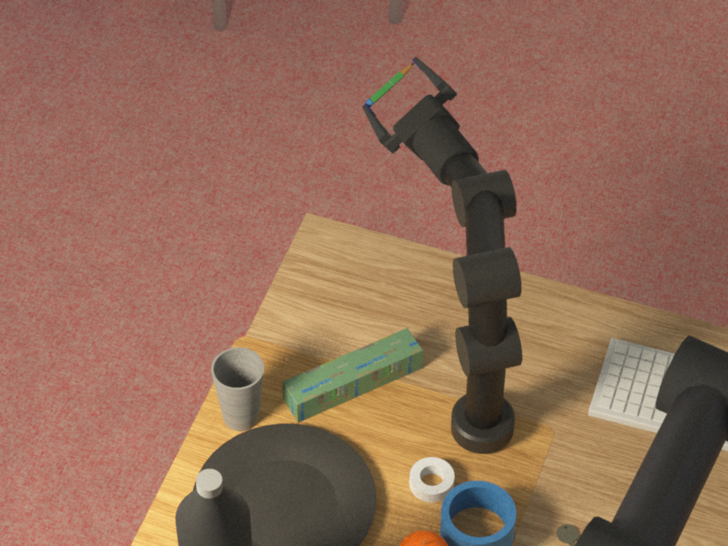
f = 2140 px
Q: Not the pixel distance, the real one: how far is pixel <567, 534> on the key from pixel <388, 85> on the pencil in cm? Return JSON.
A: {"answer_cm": 68}
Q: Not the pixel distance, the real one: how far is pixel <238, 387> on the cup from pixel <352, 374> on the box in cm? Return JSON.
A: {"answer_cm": 15}
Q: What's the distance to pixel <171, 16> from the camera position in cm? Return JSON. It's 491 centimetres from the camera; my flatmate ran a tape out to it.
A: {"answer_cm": 491}
